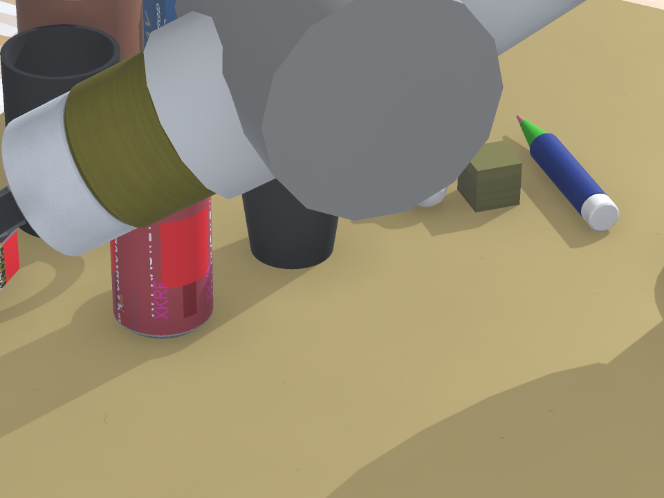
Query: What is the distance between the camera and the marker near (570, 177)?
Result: 53.2 inches.
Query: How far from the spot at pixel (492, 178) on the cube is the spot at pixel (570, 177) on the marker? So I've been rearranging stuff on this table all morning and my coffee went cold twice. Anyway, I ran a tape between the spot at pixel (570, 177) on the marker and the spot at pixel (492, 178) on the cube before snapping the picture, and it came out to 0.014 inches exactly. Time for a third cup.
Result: 0.014 inches can't be right. It looks like about 1.8 inches.
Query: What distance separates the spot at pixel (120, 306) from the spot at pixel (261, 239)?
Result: 3.8 inches.
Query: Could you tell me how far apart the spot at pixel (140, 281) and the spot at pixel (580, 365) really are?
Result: 9.1 inches.
